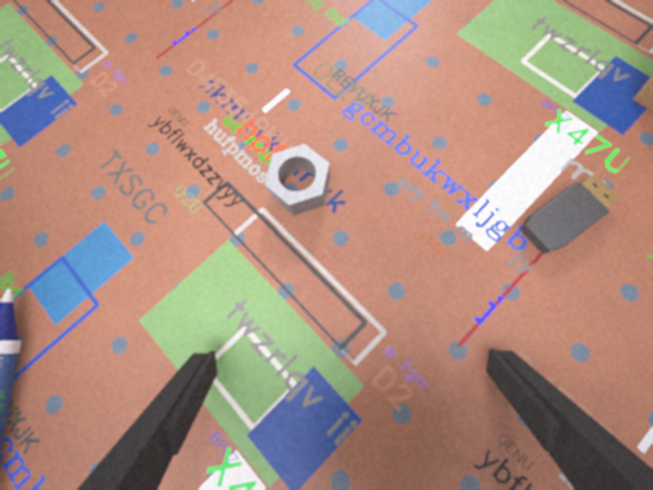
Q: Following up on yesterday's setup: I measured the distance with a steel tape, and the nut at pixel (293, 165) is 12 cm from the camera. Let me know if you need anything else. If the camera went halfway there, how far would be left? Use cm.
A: 6
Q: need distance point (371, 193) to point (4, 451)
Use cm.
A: 15.1
